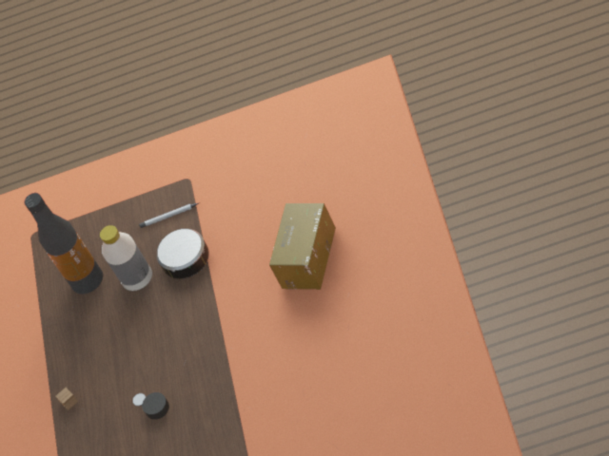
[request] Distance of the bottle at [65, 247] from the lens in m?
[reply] 2.95
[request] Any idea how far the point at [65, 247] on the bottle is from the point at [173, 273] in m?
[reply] 0.19
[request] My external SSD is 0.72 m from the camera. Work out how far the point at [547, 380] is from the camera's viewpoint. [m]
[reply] 3.56
